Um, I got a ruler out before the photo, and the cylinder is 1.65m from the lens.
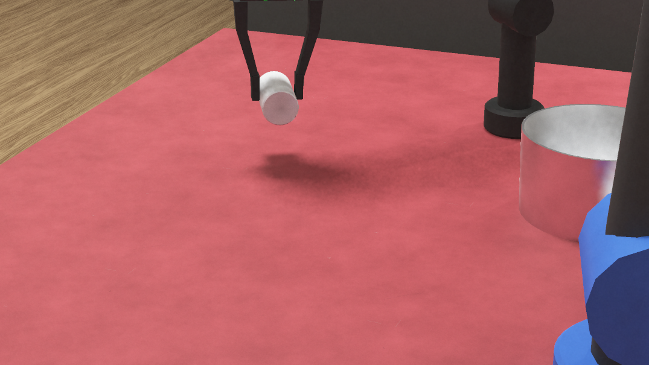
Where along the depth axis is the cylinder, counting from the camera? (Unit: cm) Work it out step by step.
Depth = 165.0 cm (from the question)
So the depth is 165.0 cm.
